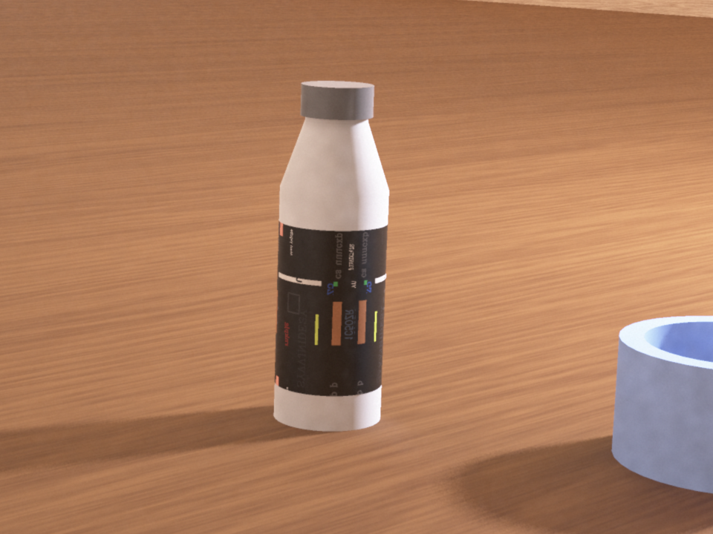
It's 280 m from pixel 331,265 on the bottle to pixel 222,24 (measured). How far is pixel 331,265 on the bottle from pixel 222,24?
About 280.2 centimetres, going by the photo. Is 280 m a typo?

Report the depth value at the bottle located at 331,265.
71.1 centimetres

